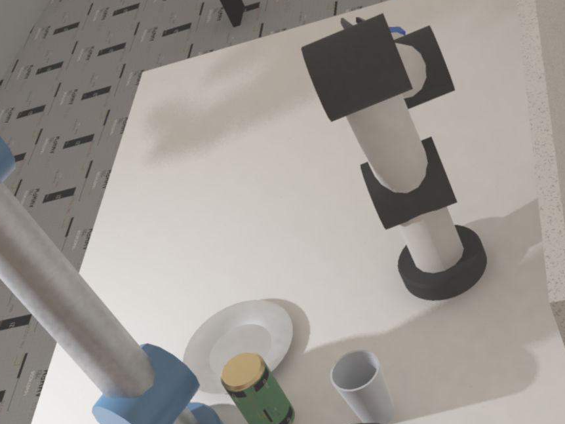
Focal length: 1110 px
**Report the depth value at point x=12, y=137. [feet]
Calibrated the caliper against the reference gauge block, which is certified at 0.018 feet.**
approx. 14.5 feet

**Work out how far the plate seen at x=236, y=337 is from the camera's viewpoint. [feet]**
approx. 5.7 feet

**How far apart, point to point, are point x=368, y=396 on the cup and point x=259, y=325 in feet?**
approx. 1.1 feet

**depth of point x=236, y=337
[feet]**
approx. 5.7 feet

